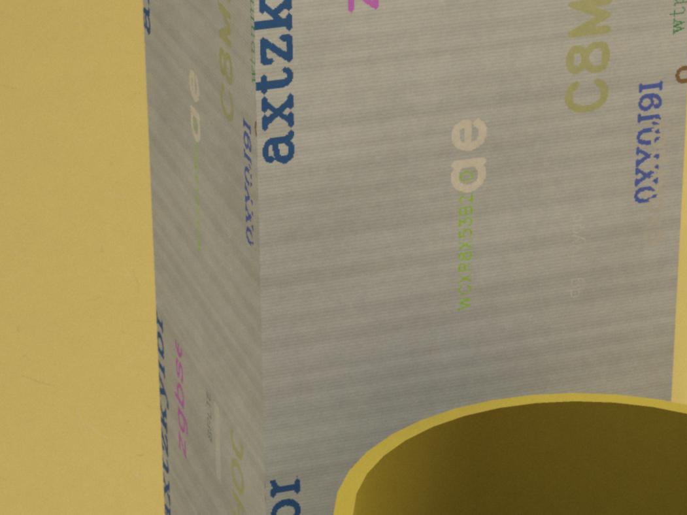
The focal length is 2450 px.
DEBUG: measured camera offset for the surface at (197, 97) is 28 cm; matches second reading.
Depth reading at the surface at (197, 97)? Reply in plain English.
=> The answer is 28 cm.
